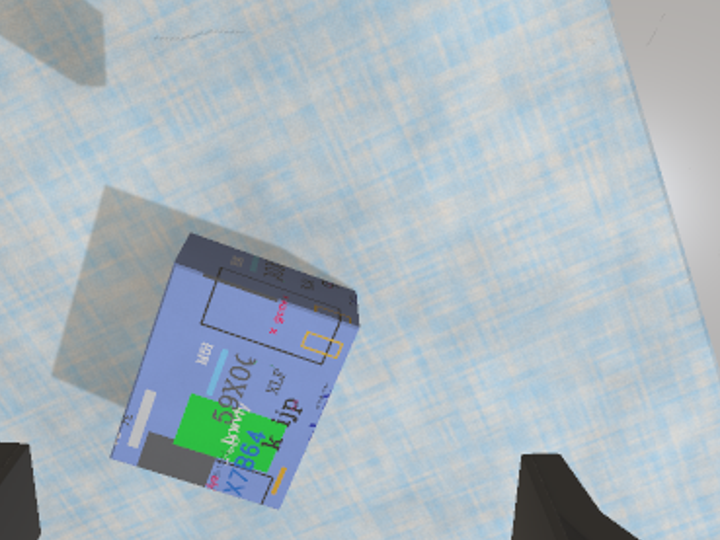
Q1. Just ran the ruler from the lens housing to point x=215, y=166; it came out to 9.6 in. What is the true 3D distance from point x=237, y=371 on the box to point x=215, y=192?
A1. 2.4 in.

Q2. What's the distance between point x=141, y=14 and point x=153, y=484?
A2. 6.8 in.

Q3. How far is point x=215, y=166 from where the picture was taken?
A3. 9.6 in.

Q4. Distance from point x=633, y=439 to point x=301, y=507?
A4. 5.2 in.

